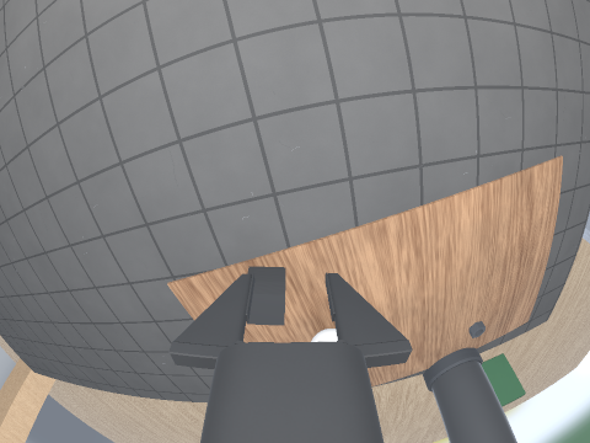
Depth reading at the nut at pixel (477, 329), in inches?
10.1 inches.
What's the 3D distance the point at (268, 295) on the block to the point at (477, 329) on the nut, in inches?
10.2 inches.
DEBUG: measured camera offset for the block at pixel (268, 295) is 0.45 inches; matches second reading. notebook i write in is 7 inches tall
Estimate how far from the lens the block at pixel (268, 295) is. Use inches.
That 0.45 inches doesn't fit this picture. I'd estimate 7.4 inches.
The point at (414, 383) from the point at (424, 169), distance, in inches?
84.3 inches.
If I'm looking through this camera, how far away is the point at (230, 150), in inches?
6.9 inches.
